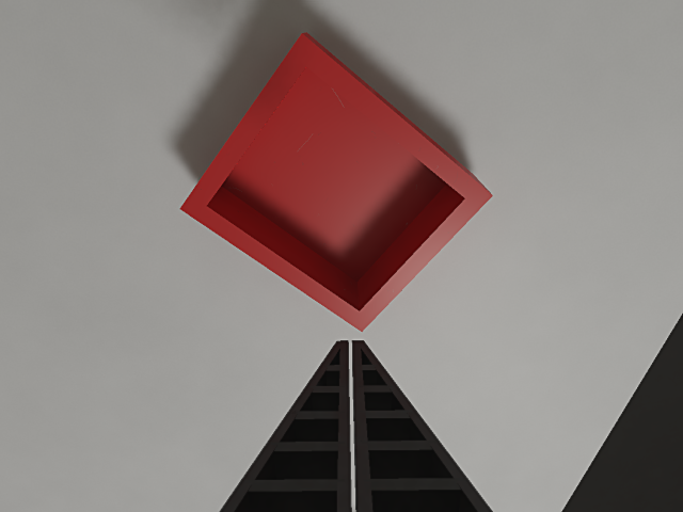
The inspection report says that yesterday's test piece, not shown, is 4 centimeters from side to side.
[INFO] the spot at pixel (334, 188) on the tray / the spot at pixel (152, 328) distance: 12 centimeters
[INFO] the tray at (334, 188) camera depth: 22 centimeters
